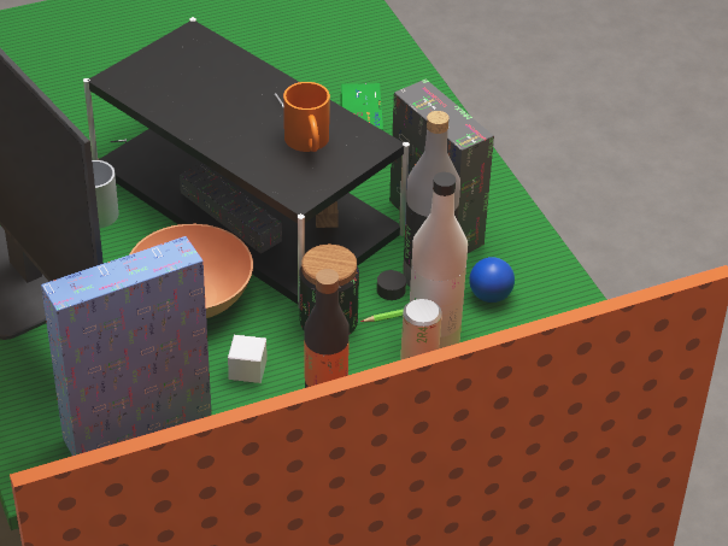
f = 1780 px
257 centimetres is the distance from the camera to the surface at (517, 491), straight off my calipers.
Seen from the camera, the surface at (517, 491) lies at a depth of 257 centimetres.
